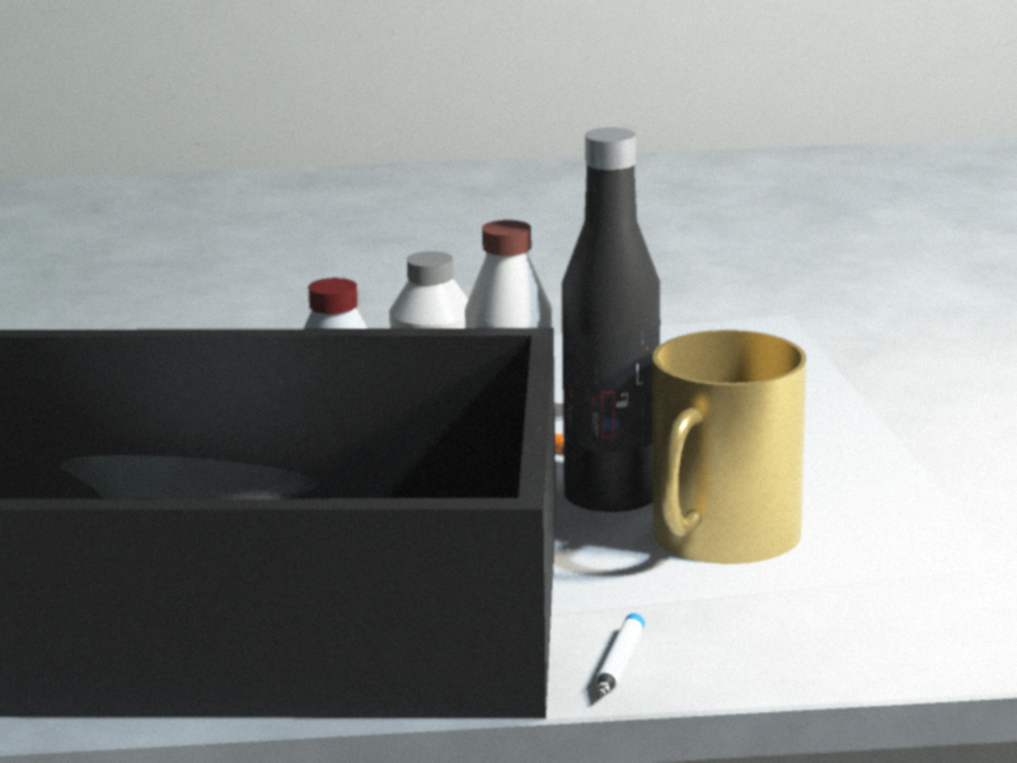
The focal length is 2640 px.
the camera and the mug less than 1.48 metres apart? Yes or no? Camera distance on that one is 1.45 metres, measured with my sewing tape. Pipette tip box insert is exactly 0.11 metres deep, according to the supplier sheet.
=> Yes.
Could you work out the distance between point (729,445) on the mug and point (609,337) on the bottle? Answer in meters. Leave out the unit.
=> 0.1
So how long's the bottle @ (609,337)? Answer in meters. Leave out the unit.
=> 0.23
